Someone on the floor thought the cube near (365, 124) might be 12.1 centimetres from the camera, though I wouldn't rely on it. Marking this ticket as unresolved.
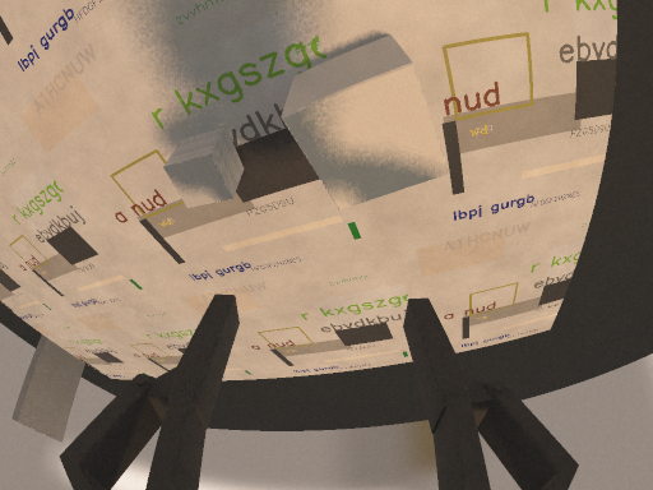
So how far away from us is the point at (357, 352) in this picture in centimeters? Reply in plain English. 44.1 centimetres from the camera.
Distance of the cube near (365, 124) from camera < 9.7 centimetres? Nope.
